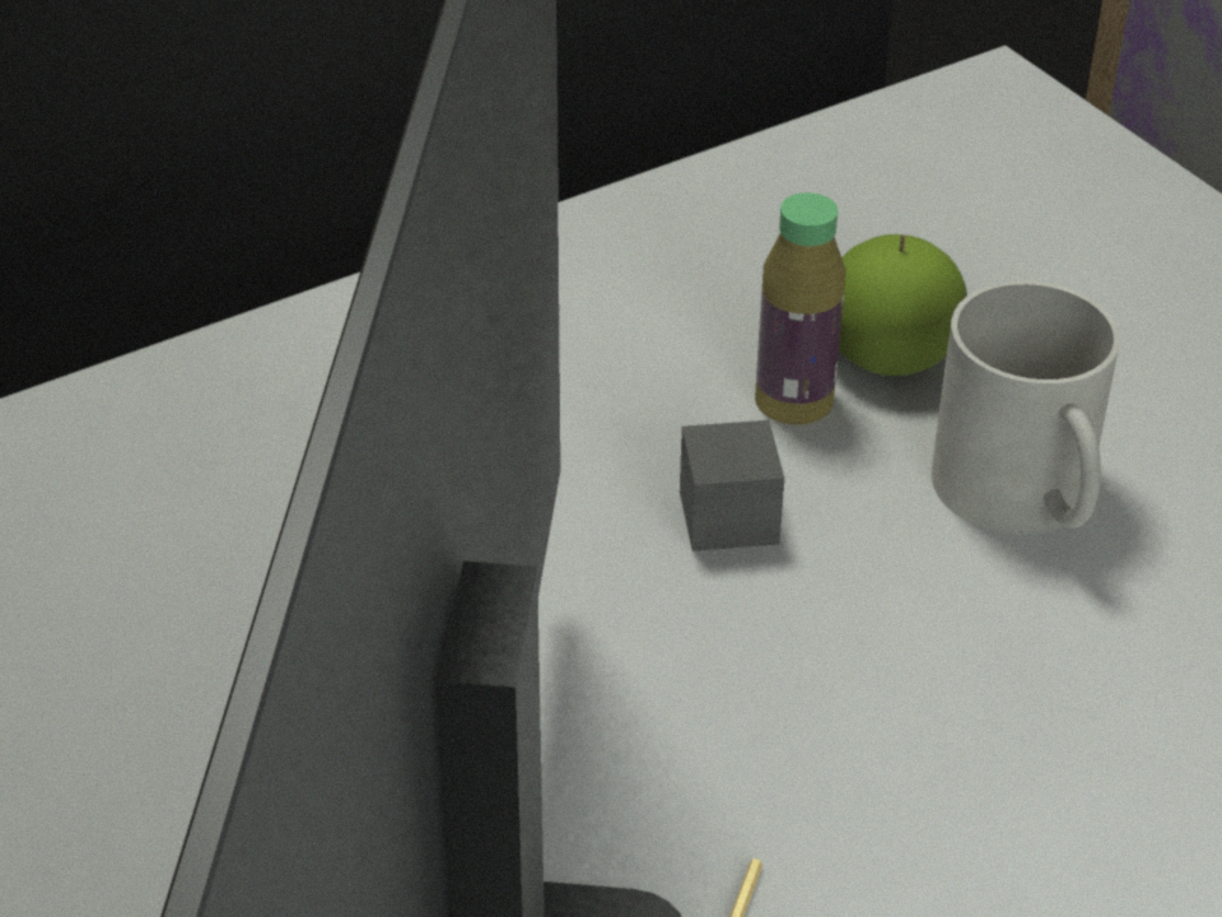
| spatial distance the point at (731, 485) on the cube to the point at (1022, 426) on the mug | 0.149 m |
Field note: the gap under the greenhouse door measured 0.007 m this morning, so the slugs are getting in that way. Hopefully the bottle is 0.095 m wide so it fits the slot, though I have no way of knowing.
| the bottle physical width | 0.043 m |
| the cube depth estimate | 1.134 m |
